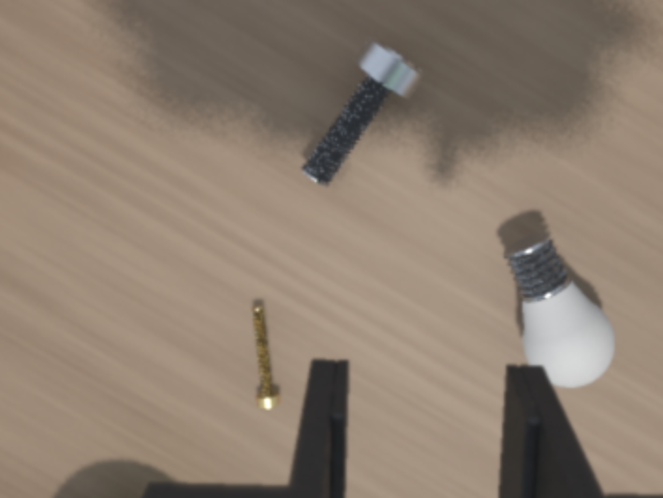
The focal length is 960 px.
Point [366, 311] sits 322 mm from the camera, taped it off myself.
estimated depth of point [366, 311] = 322 mm
